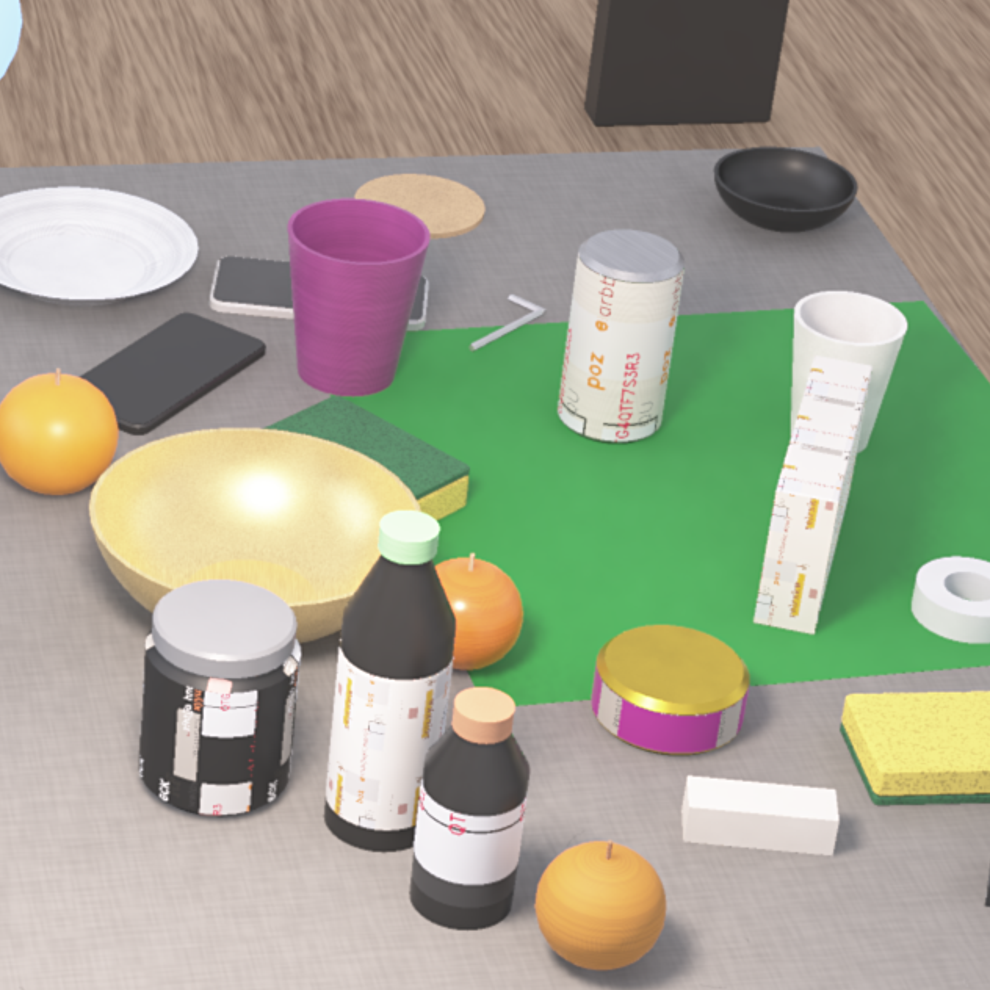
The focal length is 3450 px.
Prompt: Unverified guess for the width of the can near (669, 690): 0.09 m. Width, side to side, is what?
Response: About 0.08 m across.

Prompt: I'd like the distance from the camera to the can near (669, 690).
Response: Its depth is about 1.89 m.

